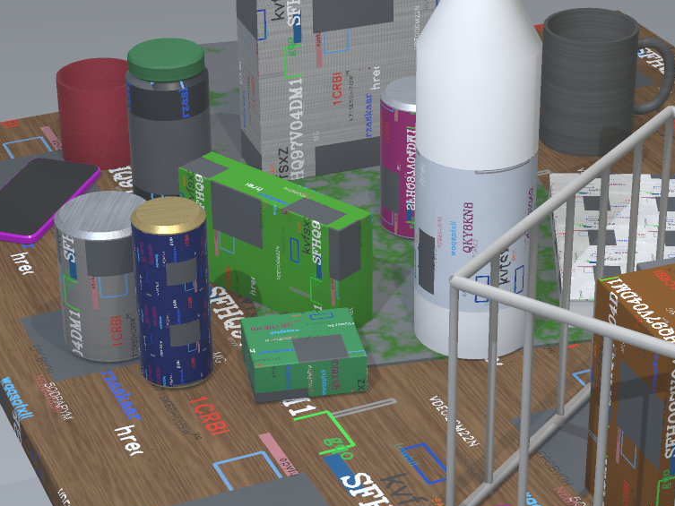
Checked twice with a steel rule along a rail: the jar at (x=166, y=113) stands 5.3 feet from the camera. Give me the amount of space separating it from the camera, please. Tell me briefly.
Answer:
That's 5.3 feet.
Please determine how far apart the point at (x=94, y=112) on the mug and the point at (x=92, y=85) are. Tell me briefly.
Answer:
I get 0.2 feet.
